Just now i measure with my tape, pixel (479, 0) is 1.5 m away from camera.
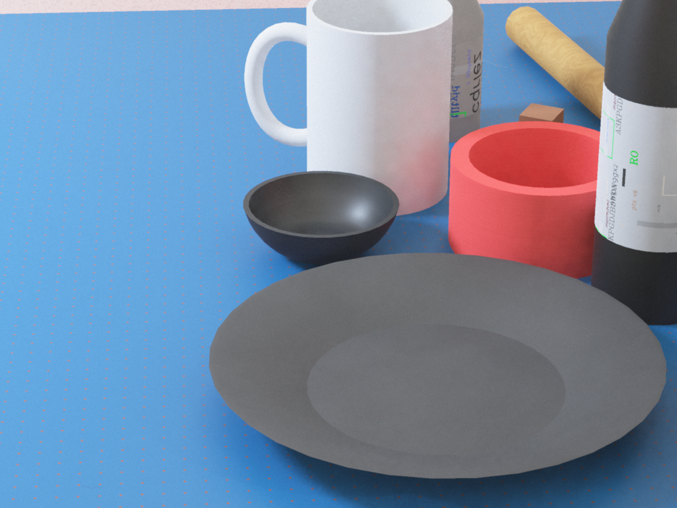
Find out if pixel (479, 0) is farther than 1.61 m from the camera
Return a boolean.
False
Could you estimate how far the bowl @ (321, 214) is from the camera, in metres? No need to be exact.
That's 1.08 m.
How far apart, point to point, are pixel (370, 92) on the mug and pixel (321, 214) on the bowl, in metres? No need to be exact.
Straight line: 0.07 m.
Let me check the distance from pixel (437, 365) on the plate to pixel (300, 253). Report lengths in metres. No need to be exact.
It comes to 0.11 m.
